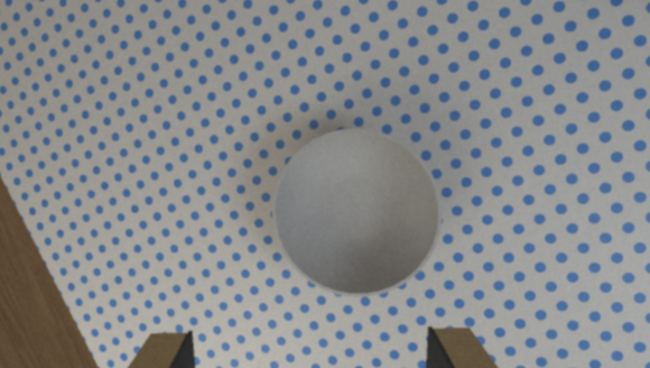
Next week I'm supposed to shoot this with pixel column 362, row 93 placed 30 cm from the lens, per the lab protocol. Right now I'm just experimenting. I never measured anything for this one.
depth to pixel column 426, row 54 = 38 cm
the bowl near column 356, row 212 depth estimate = 40 cm
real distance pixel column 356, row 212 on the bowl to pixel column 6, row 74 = 44 cm
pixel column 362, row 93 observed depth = 40 cm
